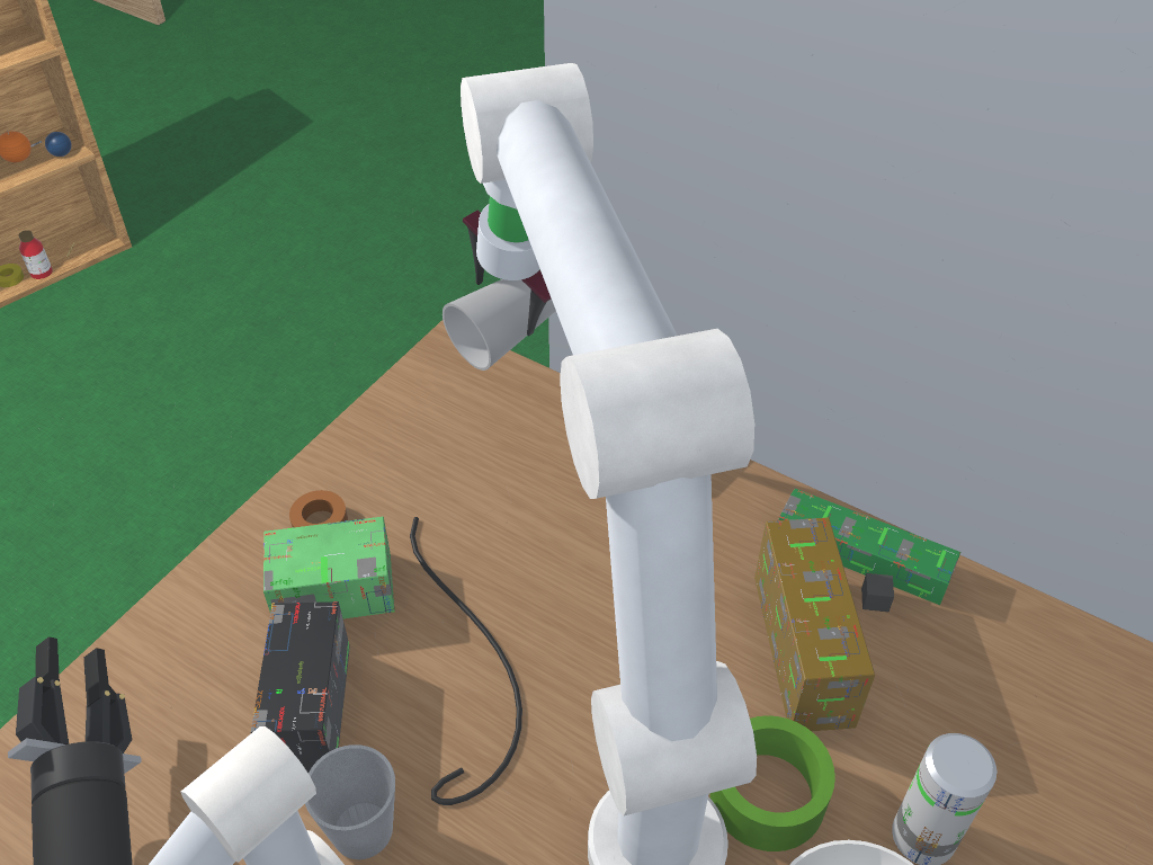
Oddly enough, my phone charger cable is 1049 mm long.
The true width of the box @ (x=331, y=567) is 77 mm.
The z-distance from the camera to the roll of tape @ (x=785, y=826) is 941 mm.
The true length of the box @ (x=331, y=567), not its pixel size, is 116 mm.
